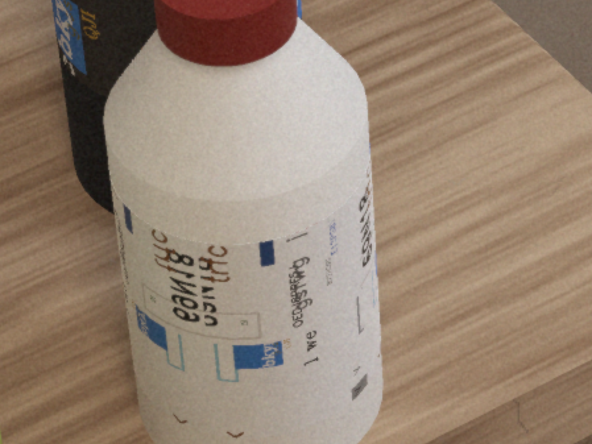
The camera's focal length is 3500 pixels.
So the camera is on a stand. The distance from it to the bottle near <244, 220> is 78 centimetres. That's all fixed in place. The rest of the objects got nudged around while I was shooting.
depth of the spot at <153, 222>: 78.9 centimetres
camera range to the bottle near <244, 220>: 78 centimetres
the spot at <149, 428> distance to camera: 85 centimetres
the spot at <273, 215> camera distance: 78.1 centimetres
